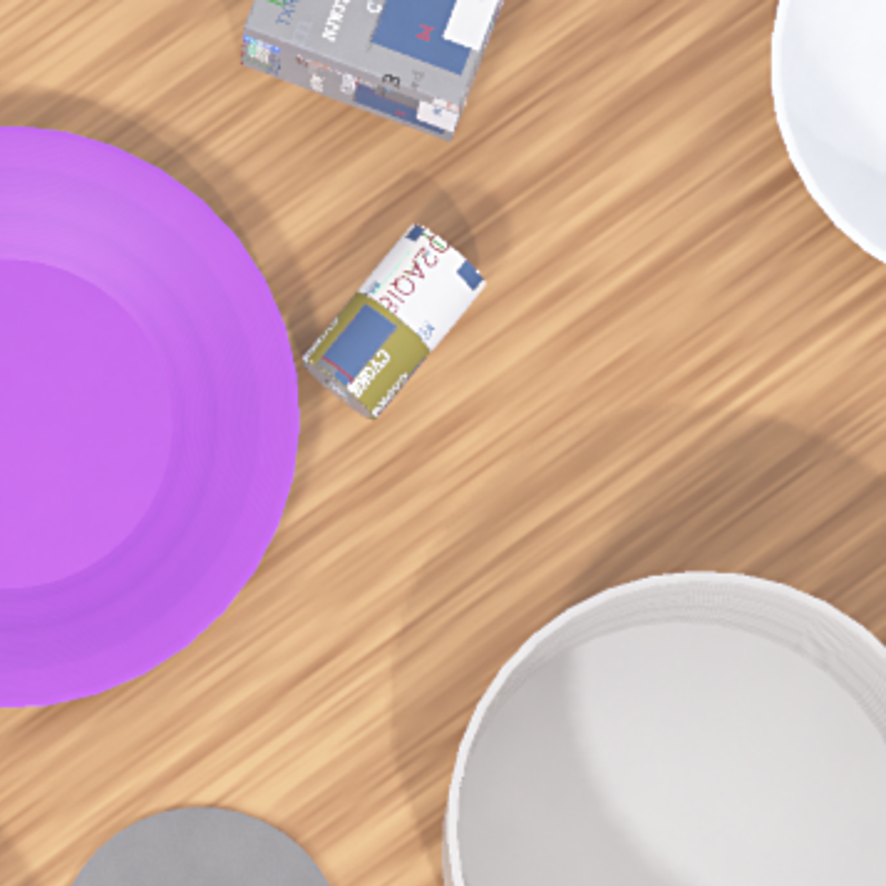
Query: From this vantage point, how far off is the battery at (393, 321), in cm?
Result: 238 cm
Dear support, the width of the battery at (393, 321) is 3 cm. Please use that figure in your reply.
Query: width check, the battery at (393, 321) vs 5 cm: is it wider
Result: no
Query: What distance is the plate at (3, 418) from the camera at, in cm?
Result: 229 cm
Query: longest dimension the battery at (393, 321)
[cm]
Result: 6 cm
